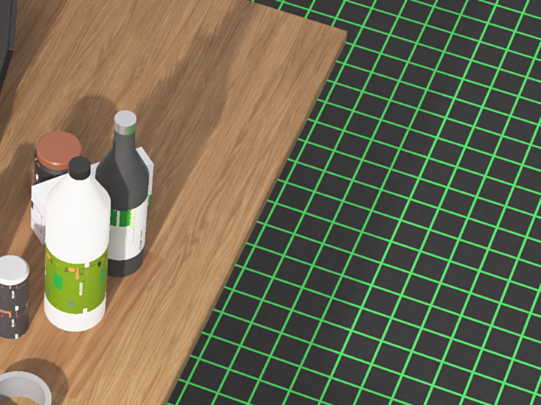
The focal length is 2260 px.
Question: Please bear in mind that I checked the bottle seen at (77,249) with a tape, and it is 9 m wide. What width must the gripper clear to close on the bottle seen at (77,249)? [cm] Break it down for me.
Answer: 9 m can't be right, so I'll go by the picture.
Depth ≈ 310.4 cm
Edge pixels: (45, 243), (107, 244)
Size in the image = √((107 − 45)² + (244 − 243)²) = 62 px
Real size = depth × size in the image ÷ focal length = 310.4 × 62 ÷ 2260 = 8.5 cm
